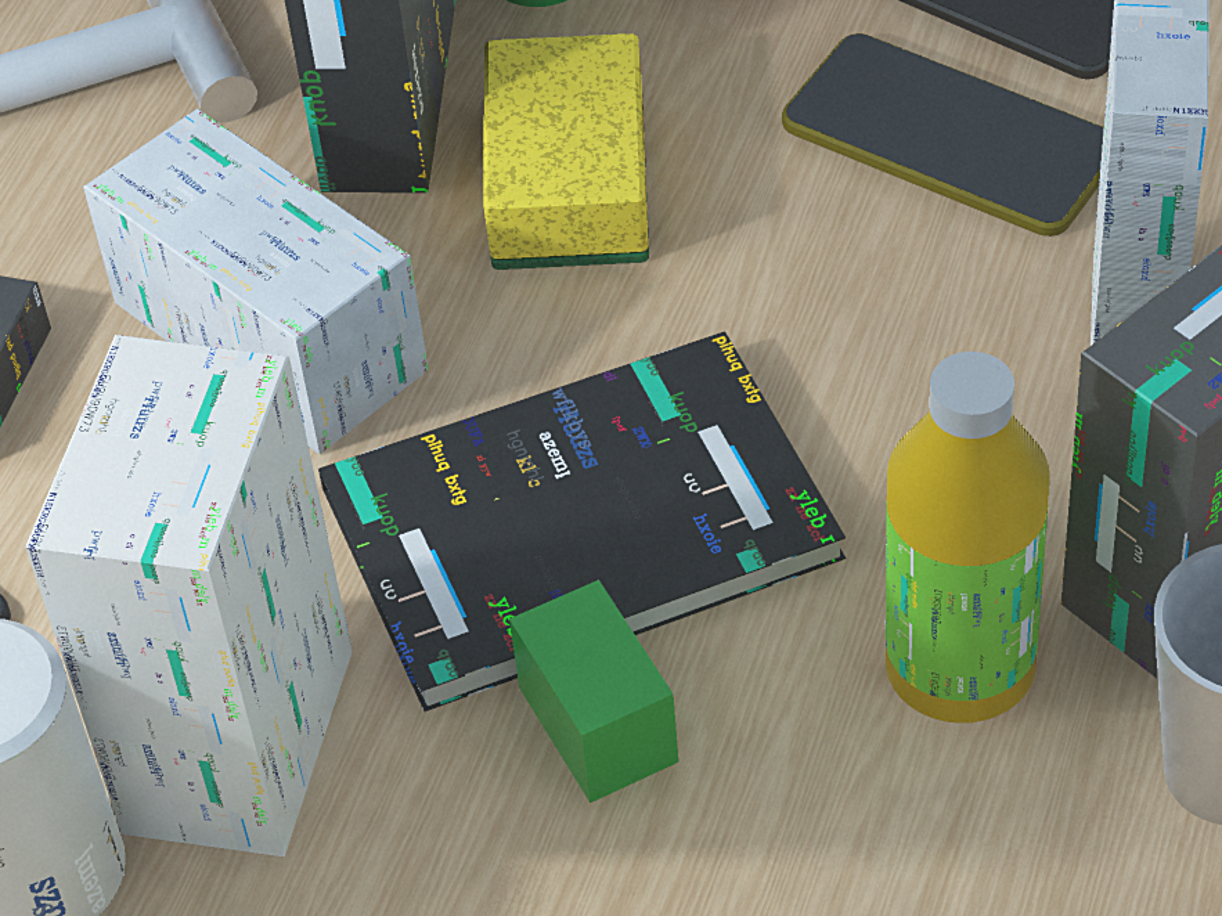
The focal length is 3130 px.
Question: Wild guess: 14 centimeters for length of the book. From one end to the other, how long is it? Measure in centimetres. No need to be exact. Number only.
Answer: 18

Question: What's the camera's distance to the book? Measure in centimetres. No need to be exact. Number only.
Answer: 127

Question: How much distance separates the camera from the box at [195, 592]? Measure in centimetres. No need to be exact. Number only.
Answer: 106

